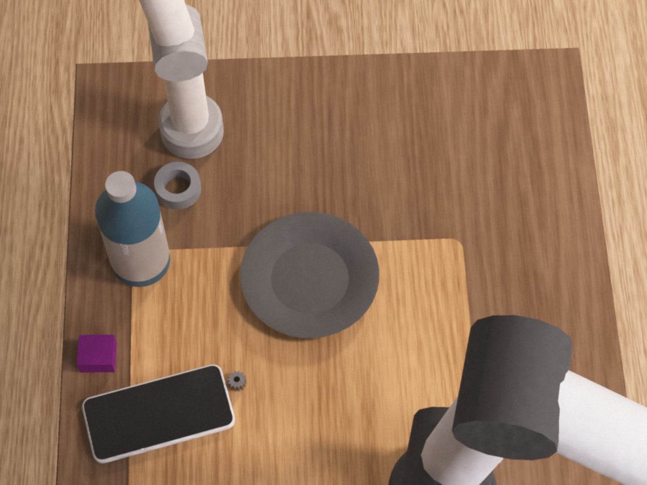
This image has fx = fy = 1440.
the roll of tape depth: 1.67 m
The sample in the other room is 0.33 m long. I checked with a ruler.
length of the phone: 0.15 m
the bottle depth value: 1.5 m
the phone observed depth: 1.54 m
